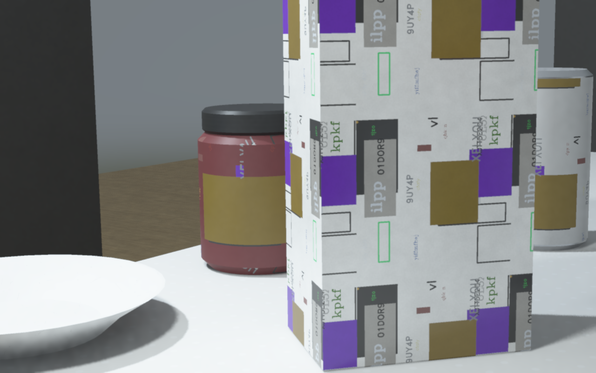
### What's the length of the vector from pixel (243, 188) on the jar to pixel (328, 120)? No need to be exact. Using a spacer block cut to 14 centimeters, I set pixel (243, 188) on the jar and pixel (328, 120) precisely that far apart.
14 centimeters

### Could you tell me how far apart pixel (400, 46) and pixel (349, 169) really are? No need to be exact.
4 centimeters

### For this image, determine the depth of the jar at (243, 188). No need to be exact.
44 centimeters

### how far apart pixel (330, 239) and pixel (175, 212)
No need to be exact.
325 centimeters

